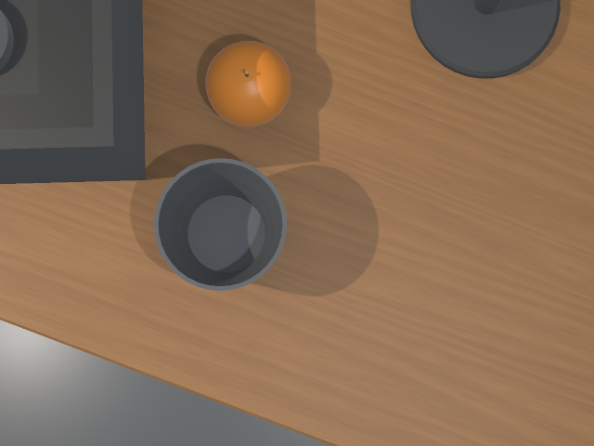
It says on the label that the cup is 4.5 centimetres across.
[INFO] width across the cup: 4.5 centimetres
